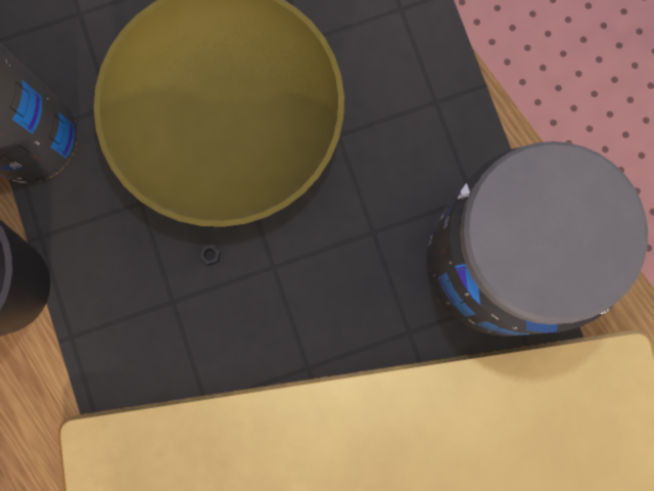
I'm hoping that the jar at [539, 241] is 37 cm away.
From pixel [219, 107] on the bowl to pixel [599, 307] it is 23.4 cm.
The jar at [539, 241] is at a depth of 34.1 cm.
